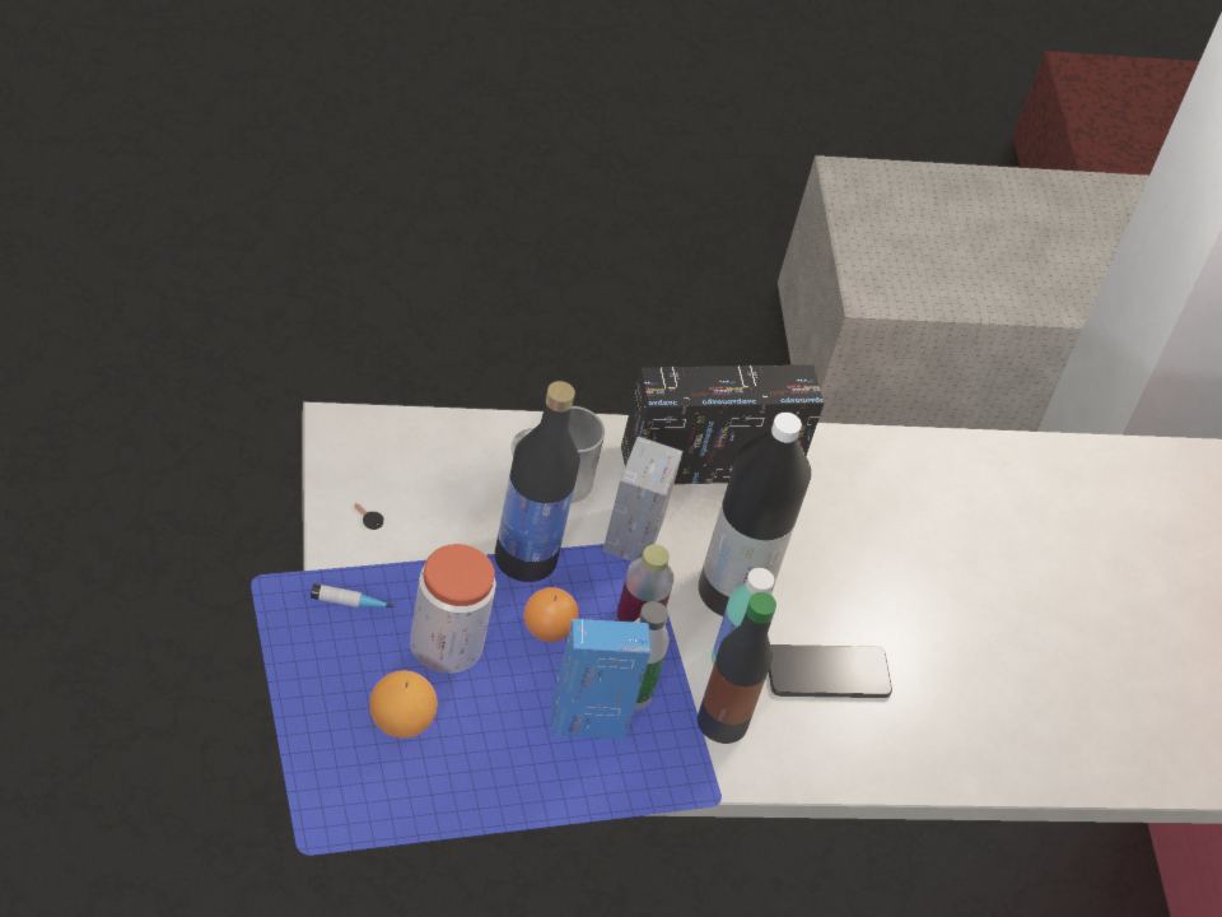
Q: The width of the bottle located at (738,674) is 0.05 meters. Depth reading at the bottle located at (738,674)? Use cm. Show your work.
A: Actual span = 5.0 cm (your figure)
Edge pixels: (715, 658), (765, 675)
Apparent span = sqrt((765 - 715)^2 + (675 - 658)^2) = 53 px
Focal length ≈ 2530 px
Depth = focal length * actual span / apparent span = 2530 * 5.0 / 53 = 238.7 cm
